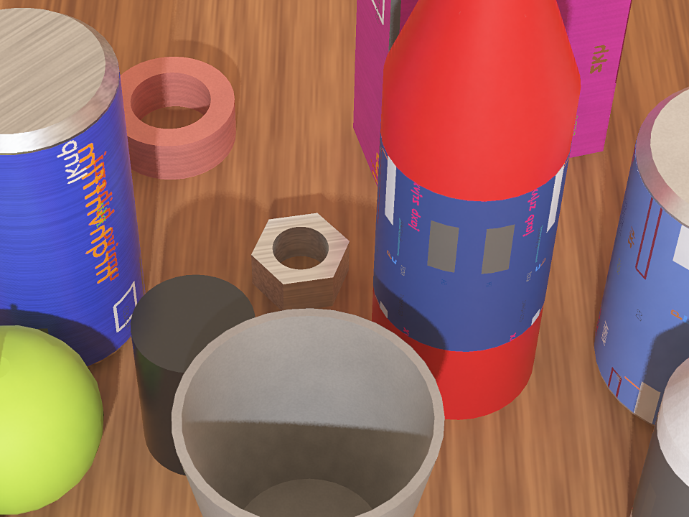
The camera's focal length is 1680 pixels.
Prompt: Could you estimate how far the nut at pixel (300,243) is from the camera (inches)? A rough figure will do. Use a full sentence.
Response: In camera coordinates, the nut at pixel (300,243) has a depth of 25 inches.

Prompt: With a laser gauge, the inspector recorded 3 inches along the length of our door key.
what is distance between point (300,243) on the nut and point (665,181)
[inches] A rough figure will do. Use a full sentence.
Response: The distance from point (300,243) on the nut to point (665,181) is 7 inches.

